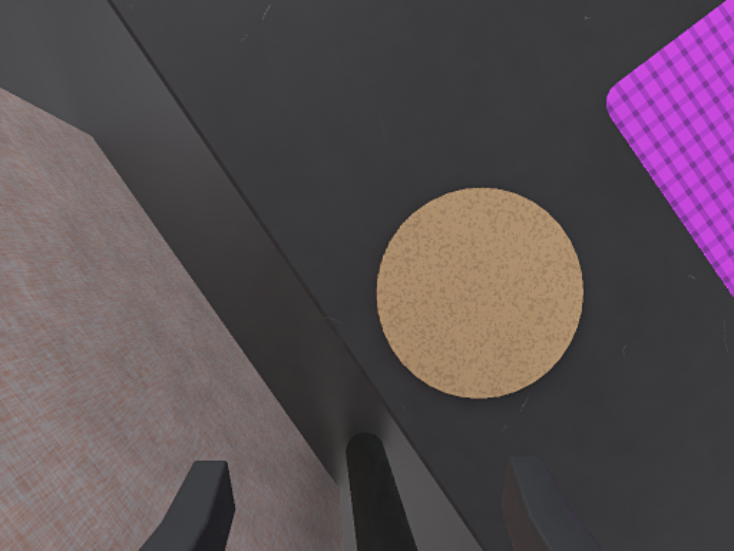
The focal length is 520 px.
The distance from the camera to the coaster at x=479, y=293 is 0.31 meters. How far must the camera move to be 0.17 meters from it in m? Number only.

0.14

